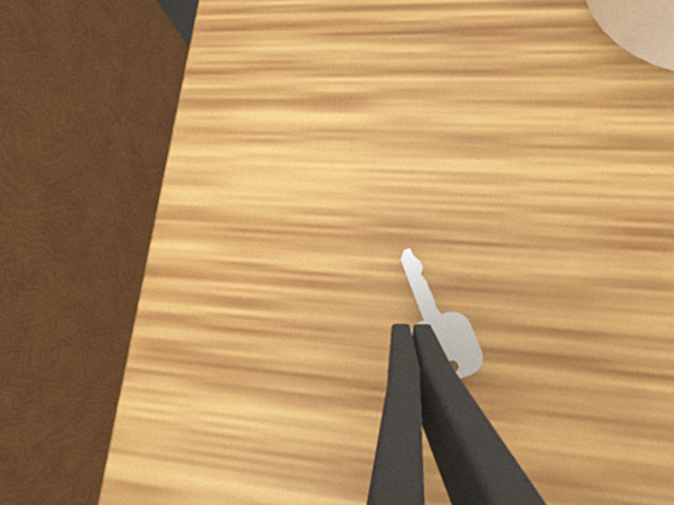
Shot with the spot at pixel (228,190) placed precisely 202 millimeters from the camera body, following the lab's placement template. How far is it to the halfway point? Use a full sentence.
That comes to 101 millimeters.
